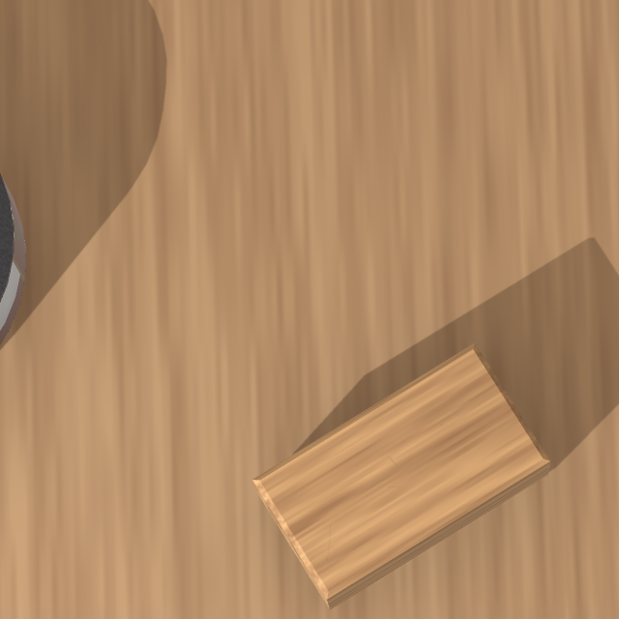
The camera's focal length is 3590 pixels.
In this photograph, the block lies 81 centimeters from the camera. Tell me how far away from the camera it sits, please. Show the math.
Depth = 81.0 cm, as given
So the depth is 81.0 cm.
